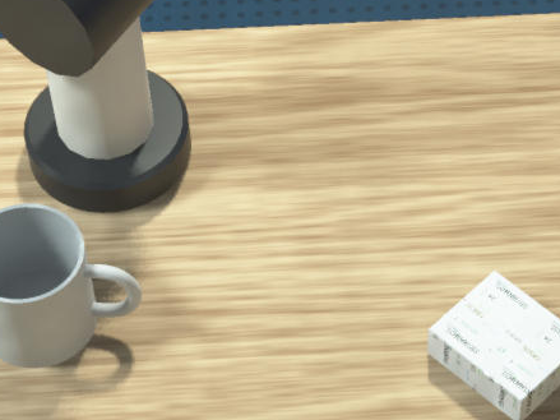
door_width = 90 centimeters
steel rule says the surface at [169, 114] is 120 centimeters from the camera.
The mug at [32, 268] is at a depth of 116 centimeters.
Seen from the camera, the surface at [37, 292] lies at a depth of 116 centimeters.
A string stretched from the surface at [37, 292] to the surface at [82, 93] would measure 12 centimeters.
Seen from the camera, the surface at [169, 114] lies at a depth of 120 centimeters.
